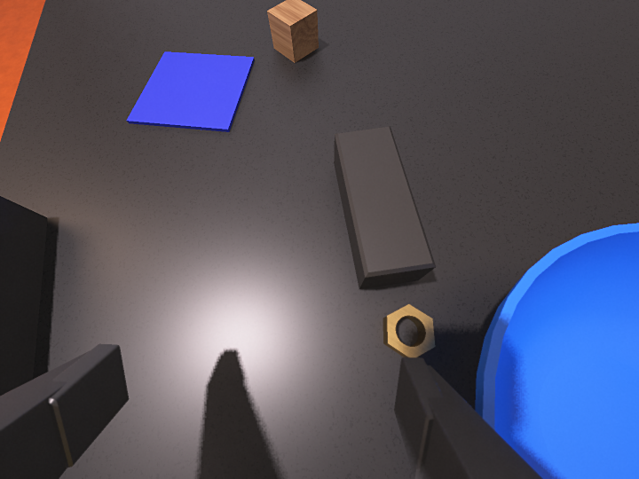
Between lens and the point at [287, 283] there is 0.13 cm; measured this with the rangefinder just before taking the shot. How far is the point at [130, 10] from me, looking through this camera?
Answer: It's about 0.23 m away.
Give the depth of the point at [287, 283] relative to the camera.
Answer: That 0.13 cm doesn't fit this picture. I'd estimate 0.13 m.
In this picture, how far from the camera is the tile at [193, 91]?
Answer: The tile at [193, 91] sits about 0.18 m away.
